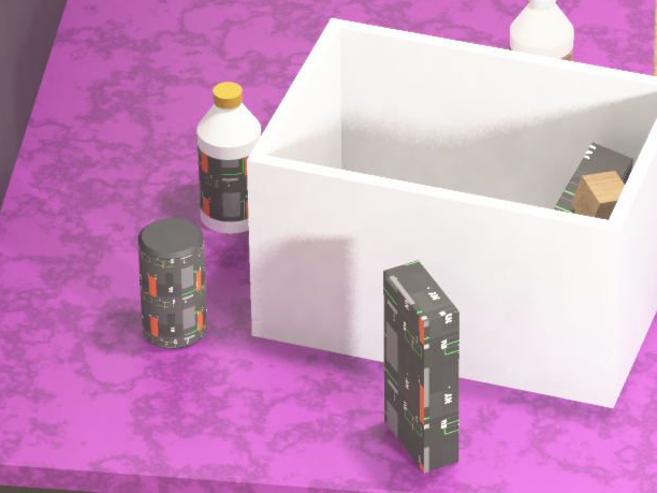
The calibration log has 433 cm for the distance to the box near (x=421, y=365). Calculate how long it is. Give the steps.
Depth ≈ 433.0 cm (as stated)
Edge pixels: (421, 264), (421, 468)
Apparent size = 468 - 264 = 204 px
Focal length ≈ 4470 px
Real size = depth * apparent size / focal length = 433.0 * 204 / 4470 = 19.8 cm
